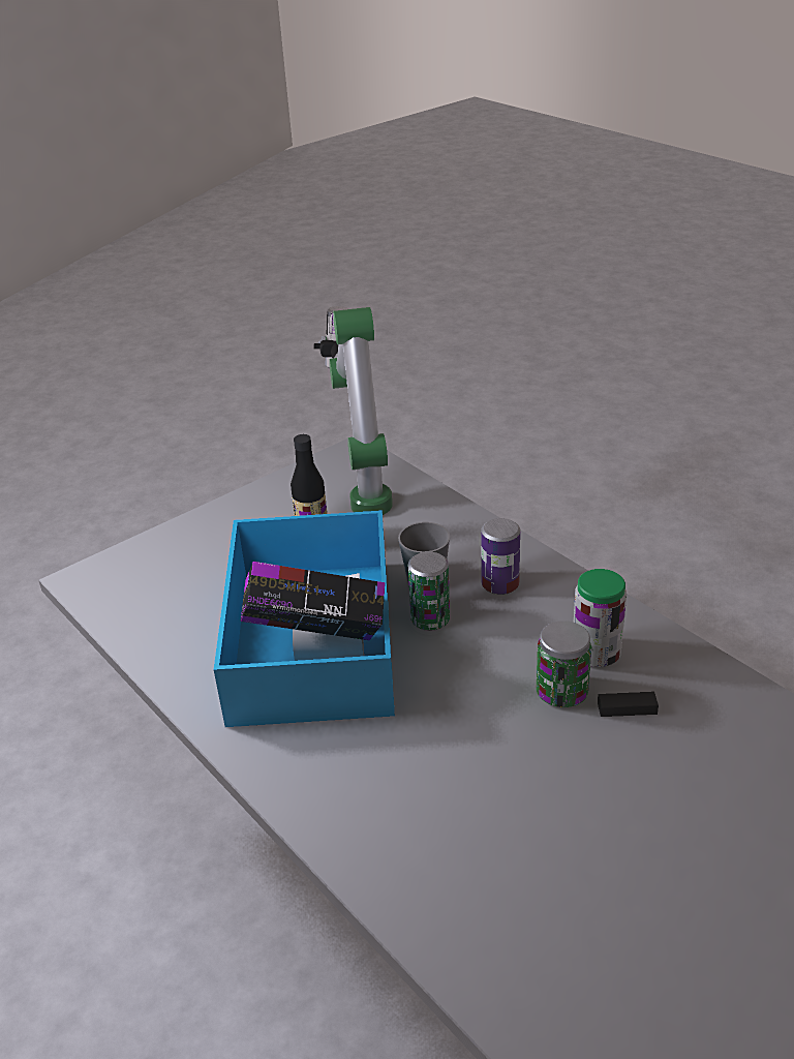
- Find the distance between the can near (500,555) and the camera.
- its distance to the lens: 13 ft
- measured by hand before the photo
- The distance from the camera to the can near (500,555) is 13 ft.
